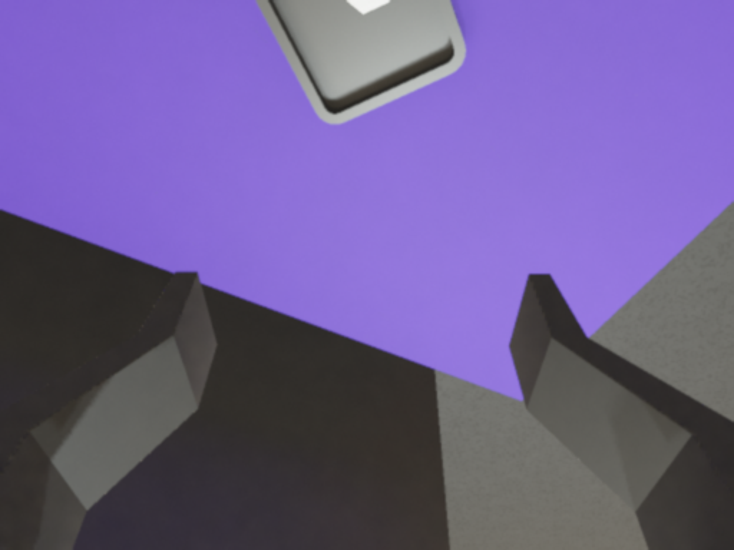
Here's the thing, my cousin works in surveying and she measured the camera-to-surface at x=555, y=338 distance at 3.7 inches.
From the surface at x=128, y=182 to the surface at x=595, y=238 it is 16.4 inches.
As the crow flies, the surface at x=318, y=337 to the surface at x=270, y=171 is 16.7 inches.
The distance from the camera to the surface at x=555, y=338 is 3.7 inches.
